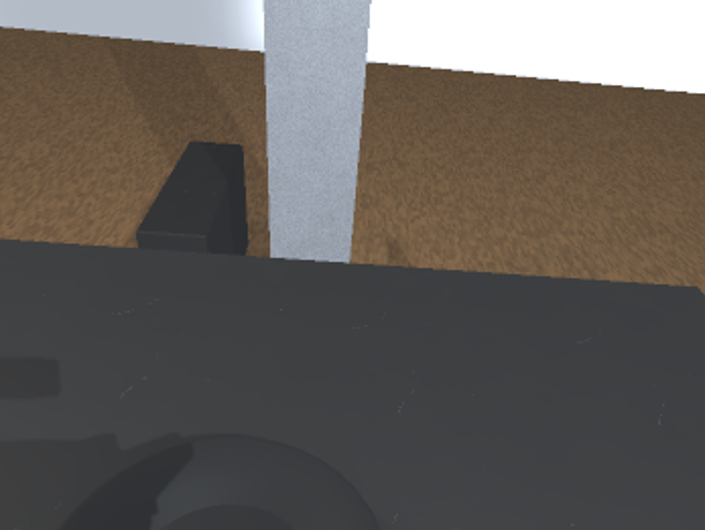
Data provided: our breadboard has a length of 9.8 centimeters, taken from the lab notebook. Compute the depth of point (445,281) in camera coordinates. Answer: 56.3 centimeters
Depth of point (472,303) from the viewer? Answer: 53.4 centimeters
